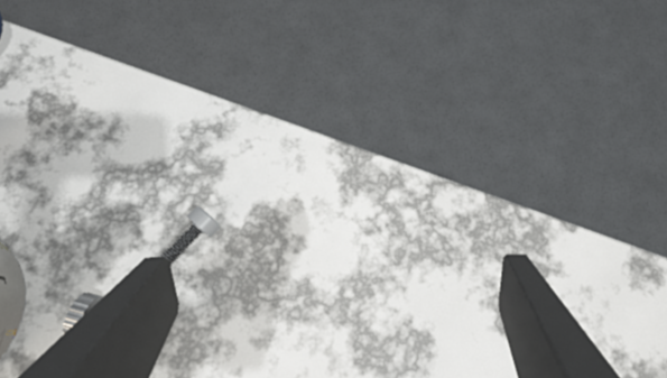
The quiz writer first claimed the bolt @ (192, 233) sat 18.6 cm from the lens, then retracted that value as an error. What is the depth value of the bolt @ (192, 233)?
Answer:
23.8 cm
